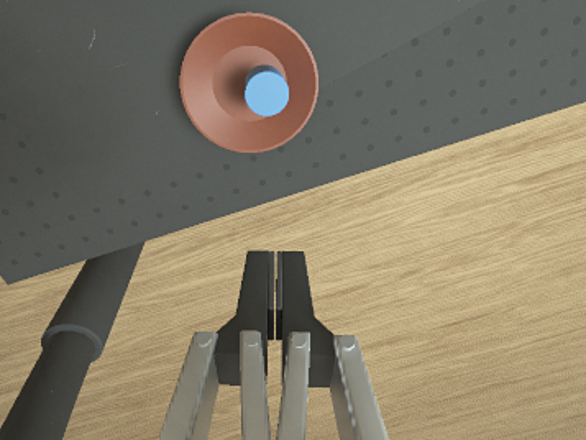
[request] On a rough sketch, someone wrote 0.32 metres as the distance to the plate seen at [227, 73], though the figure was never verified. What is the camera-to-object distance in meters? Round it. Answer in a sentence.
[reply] Measured from the camera, the plate seen at [227, 73] is 0.4 metres away.
